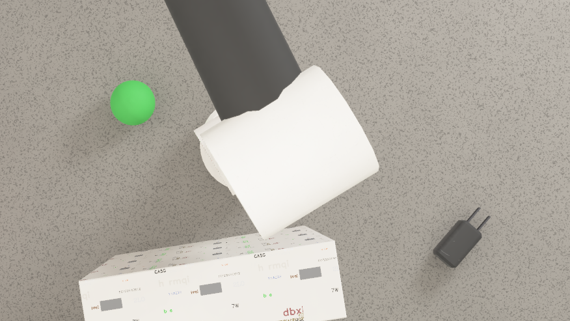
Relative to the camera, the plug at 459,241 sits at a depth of 1.026 metres.
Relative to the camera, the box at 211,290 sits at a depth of 0.762 metres.
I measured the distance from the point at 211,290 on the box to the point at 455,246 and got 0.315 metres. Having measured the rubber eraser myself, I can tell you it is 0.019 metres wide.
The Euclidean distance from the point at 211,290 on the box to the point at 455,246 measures 0.315 metres.
